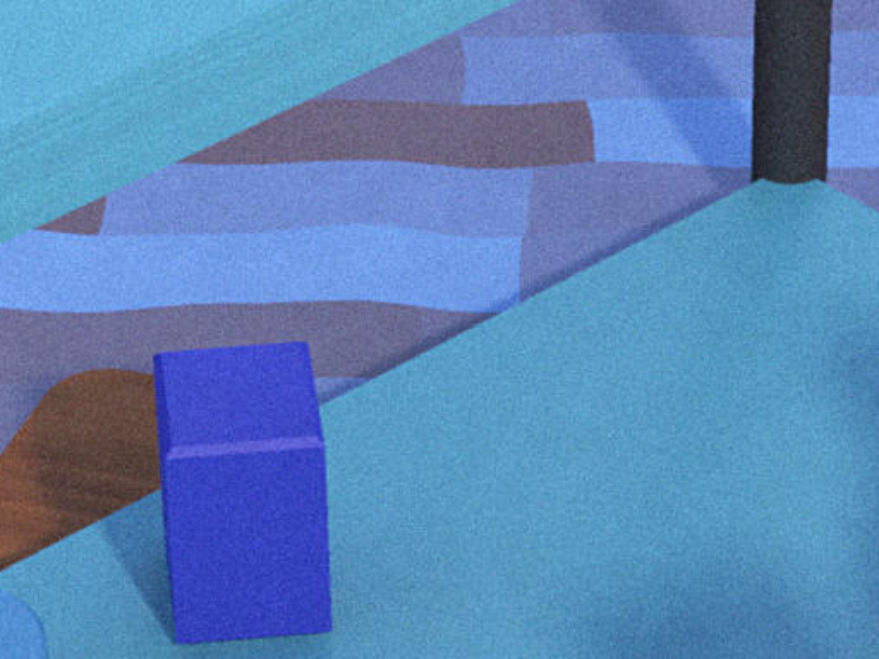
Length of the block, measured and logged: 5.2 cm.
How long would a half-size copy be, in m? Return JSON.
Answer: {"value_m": 0.026}
